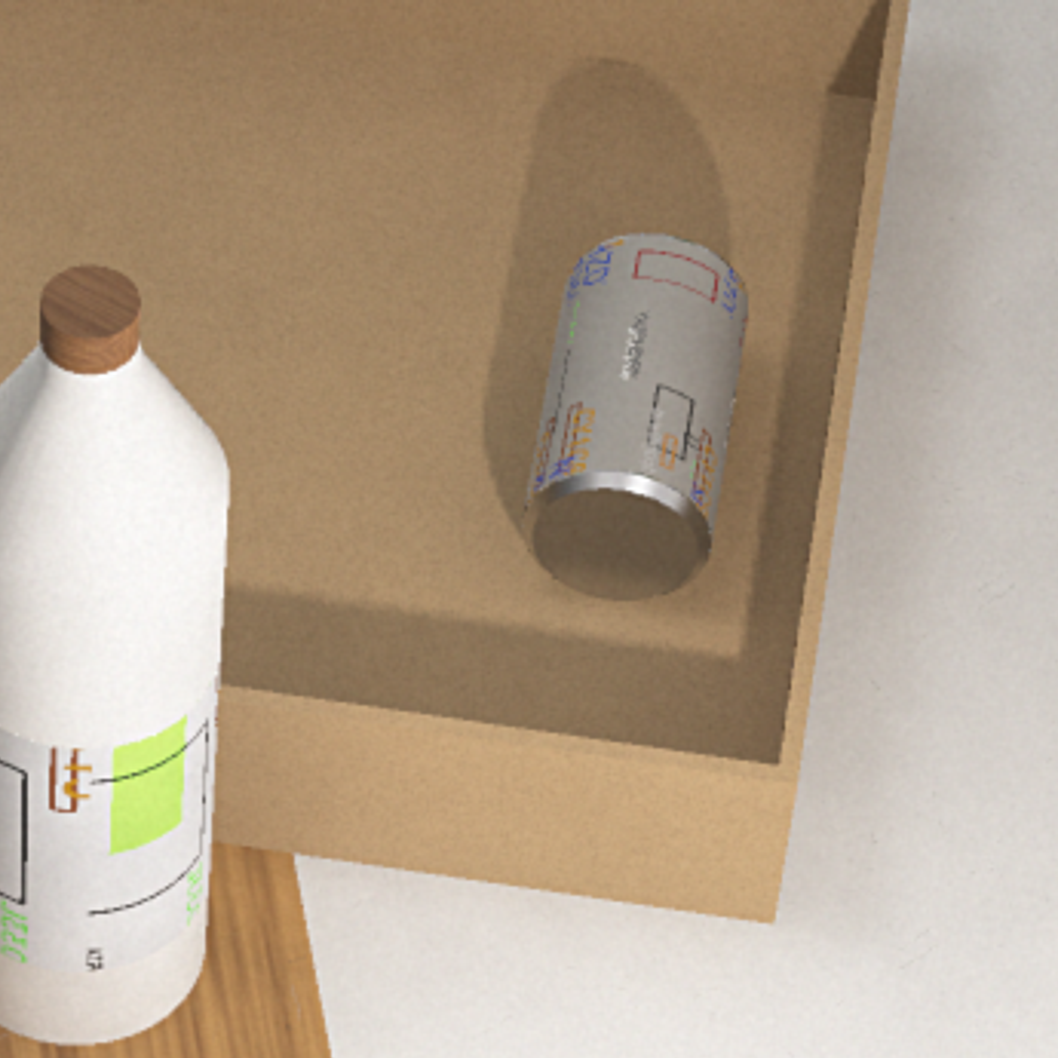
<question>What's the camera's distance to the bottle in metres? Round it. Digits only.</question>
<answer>2</answer>
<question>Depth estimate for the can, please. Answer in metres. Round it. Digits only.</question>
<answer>2.2</answer>
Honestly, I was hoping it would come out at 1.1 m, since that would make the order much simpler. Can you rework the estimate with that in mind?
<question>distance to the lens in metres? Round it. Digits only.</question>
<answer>2.2</answer>
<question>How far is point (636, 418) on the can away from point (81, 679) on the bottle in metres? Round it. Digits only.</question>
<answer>0.3</answer>
